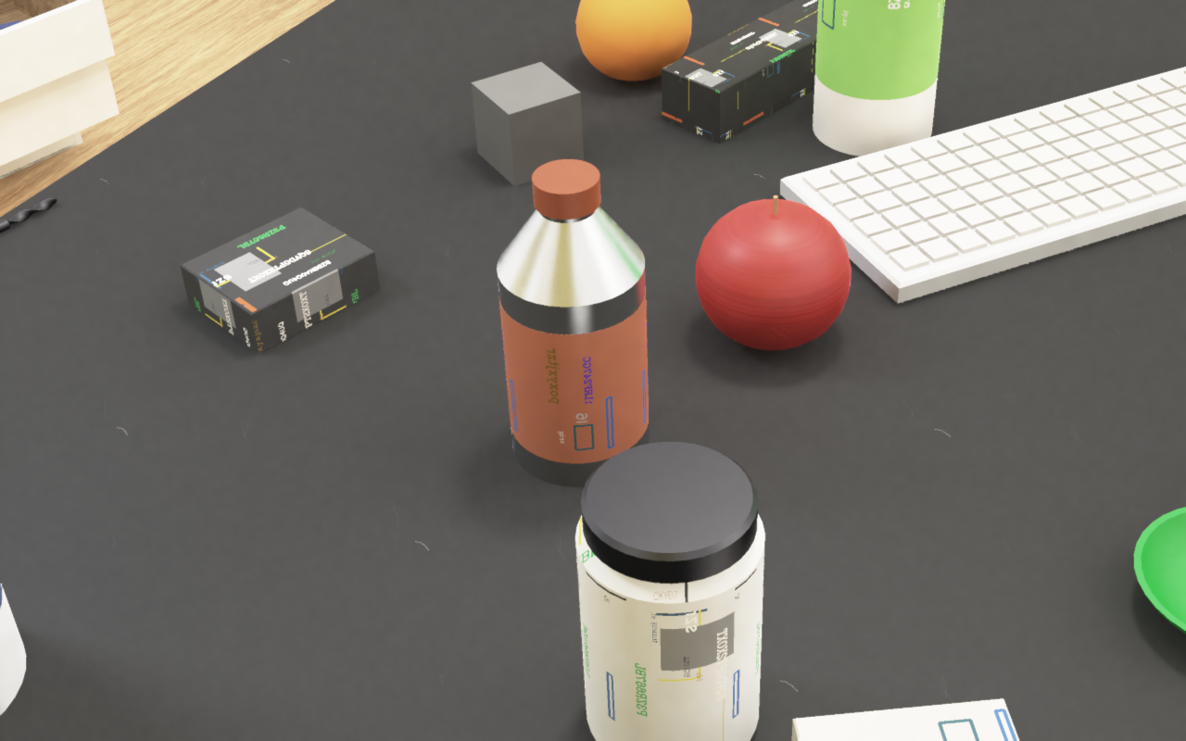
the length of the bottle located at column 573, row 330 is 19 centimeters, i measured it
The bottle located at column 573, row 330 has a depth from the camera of 86 centimeters.
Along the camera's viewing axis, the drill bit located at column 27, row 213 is 118.1 centimeters out.
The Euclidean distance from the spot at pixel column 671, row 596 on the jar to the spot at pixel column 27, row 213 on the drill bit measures 69.9 centimeters.
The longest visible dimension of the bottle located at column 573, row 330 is 19 centimeters.
